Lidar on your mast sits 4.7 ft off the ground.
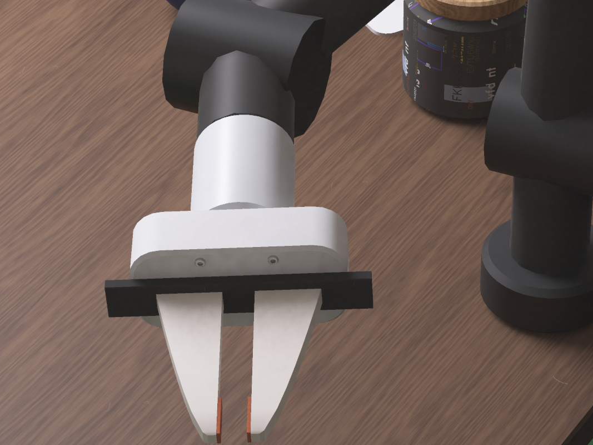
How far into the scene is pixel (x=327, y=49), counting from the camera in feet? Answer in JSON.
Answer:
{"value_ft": 4.6}
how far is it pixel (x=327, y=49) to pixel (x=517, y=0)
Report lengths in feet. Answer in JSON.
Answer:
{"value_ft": 1.3}
